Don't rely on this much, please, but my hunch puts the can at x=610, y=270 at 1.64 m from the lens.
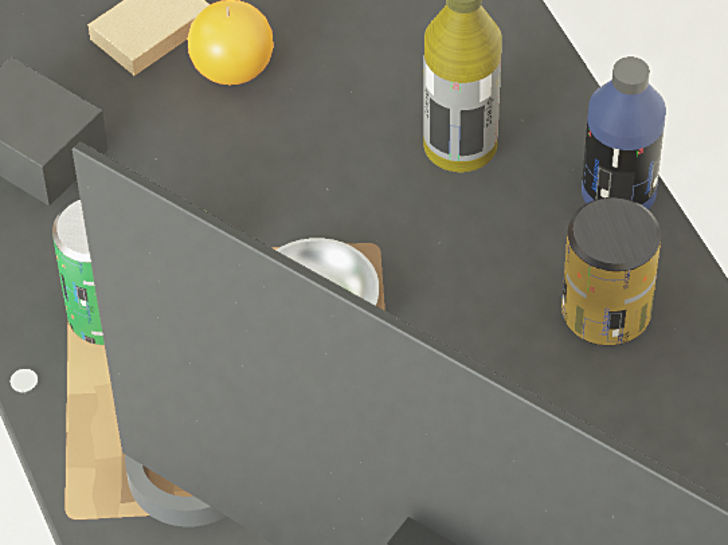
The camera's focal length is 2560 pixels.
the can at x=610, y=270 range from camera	2.01 m
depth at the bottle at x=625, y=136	2.09 m
